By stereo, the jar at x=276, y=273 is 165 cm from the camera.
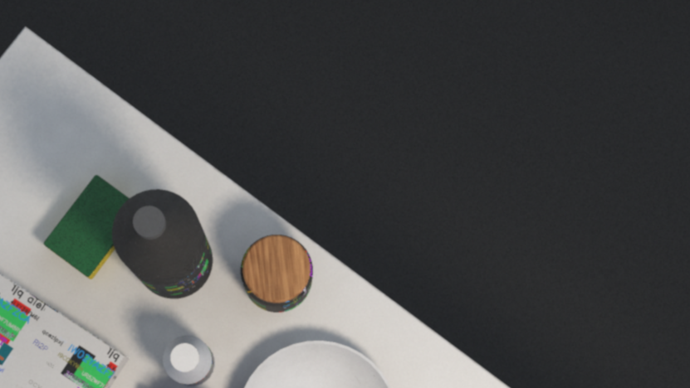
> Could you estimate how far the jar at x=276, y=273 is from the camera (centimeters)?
165 cm.
